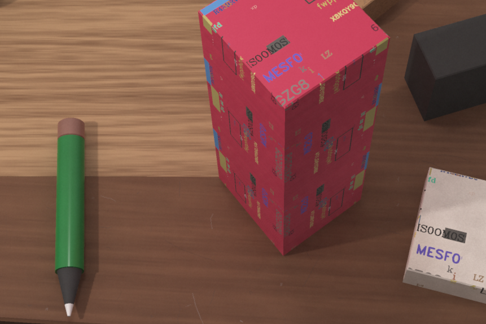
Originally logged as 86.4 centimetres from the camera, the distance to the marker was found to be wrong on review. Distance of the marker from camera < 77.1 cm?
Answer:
Yes.
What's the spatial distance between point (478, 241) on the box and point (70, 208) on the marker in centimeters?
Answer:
approx 26.5 cm
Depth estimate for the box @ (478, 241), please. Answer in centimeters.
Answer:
I'd say 61.5 cm.
